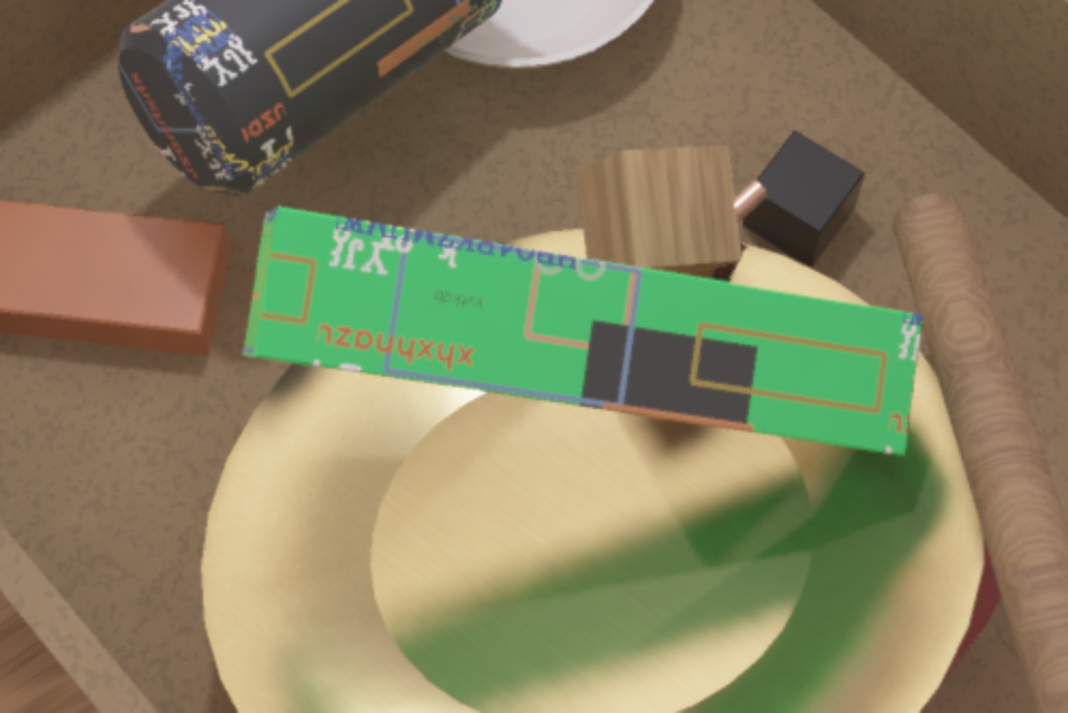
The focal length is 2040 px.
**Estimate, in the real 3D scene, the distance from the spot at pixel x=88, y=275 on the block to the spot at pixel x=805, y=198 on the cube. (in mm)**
267 mm.

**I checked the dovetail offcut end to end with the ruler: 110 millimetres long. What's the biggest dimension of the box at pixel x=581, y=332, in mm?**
205 mm.

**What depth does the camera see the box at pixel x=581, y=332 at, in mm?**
612 mm.

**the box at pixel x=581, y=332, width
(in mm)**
43 mm.

